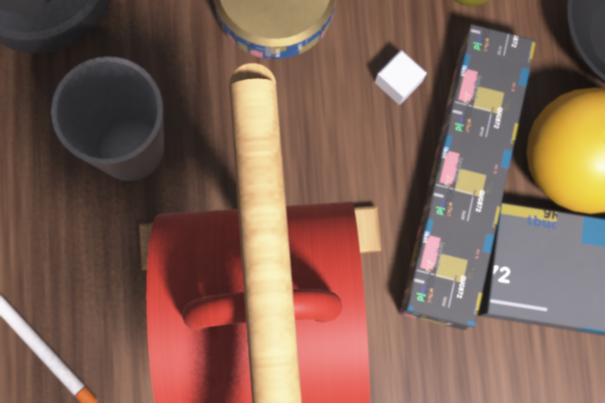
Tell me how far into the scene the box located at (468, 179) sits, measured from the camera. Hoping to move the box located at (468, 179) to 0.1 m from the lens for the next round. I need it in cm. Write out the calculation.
Physical span ≈ 19.9 cm
Endpoints: (436, 322), (502, 32)
Span in the image = √((502 - 436)² + (322 - 32)²) = 297 px
Focal length ≈ 990 px
Distance from the camera = focal length × physical span / span in the image = 990 × 19.9 / 297 = 66.3 cm
